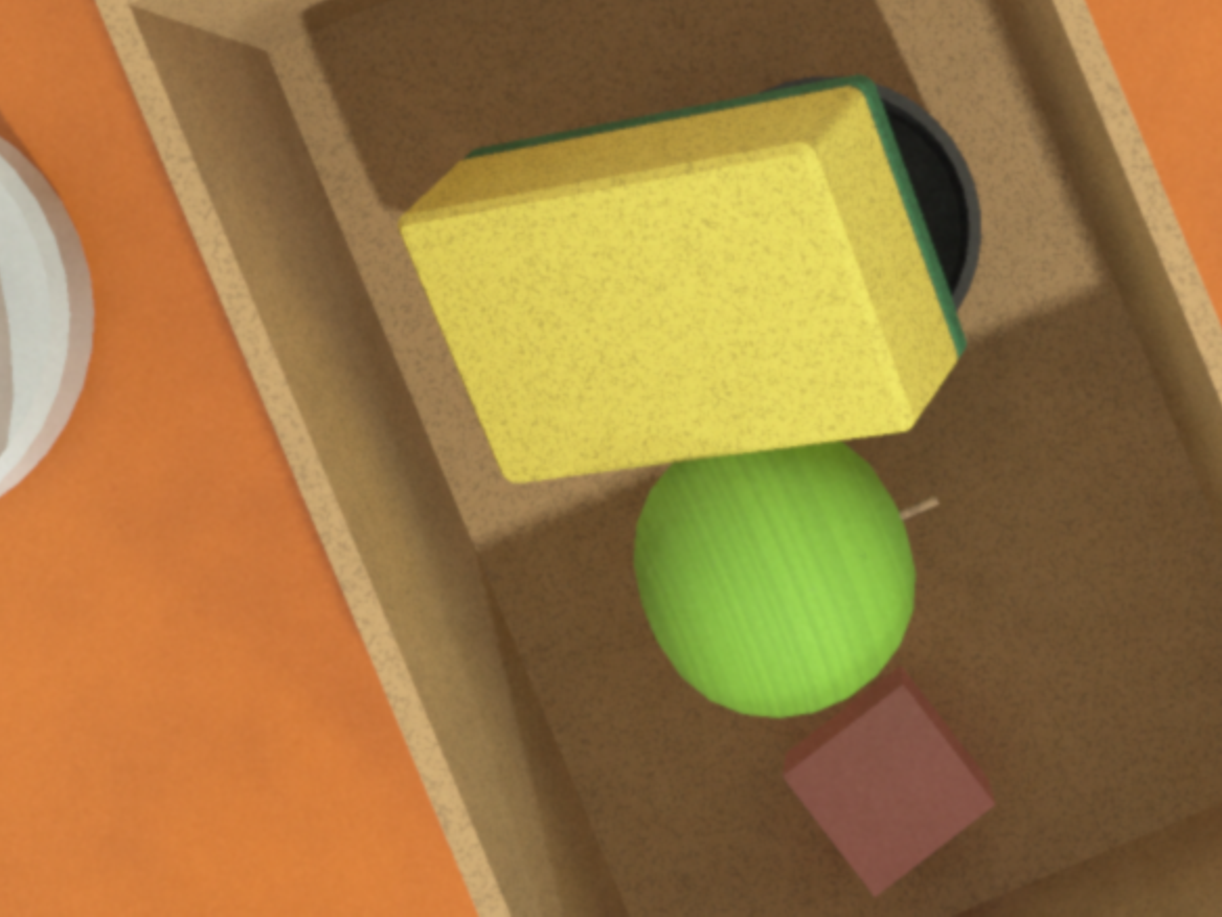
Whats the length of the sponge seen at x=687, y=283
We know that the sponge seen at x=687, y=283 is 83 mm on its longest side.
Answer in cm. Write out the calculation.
Actual size = 8.3 cm, as given
No estimate is needed, so the answer is 8.3 cm.
